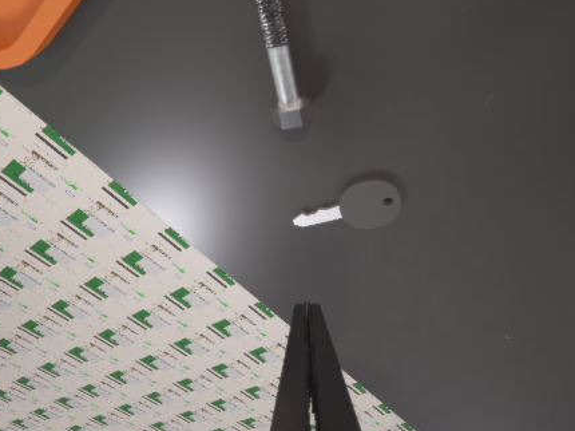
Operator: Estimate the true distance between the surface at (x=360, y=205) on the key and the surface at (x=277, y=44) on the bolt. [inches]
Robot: ~3 inches
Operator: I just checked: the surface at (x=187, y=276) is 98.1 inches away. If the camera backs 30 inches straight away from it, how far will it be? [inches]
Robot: It works out to 128.1 inches.
